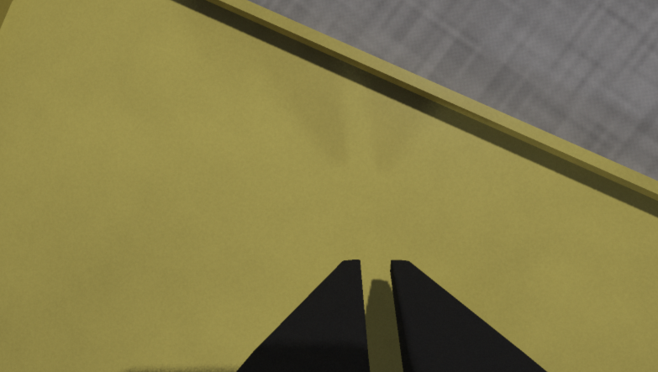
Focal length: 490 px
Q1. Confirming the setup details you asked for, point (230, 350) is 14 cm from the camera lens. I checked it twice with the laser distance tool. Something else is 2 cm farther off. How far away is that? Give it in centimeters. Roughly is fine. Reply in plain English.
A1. Going by the figure you gave, it's 16 cm.

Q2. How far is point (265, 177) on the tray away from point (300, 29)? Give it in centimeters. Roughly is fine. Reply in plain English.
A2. I get 4 cm.

